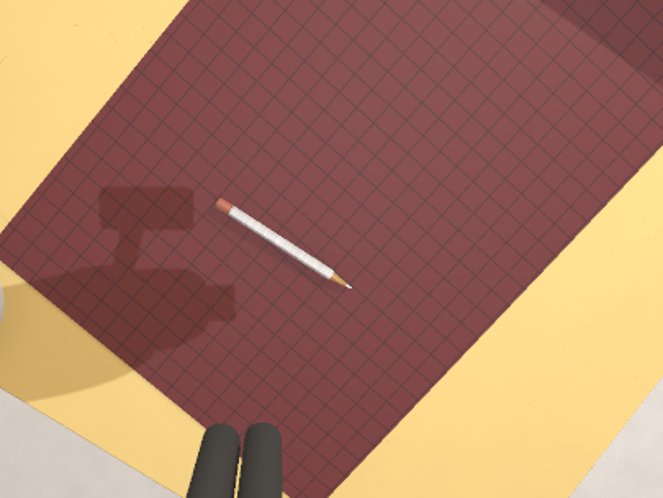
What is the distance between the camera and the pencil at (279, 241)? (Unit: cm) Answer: I'd say 38.6 centimetres.
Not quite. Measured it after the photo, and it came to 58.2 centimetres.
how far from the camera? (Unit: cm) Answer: That's 58.2 centimetres.
